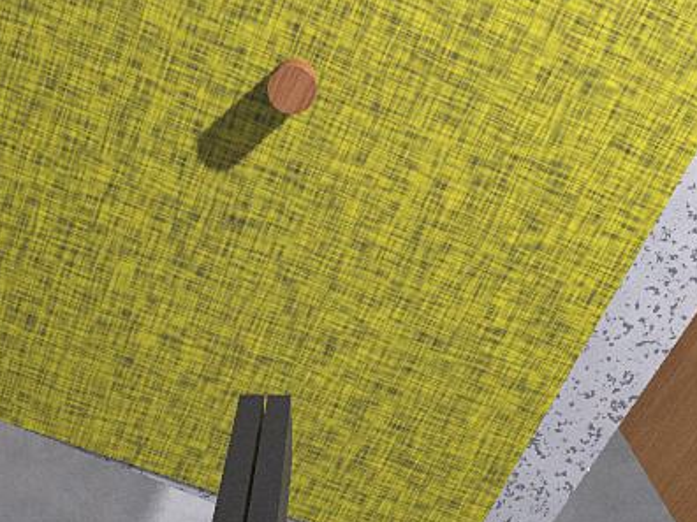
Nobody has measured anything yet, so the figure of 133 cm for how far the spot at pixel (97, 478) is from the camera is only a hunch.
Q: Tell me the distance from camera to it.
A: 129 cm
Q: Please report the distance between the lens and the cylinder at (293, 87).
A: 37 cm
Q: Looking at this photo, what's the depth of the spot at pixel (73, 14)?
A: 38 cm
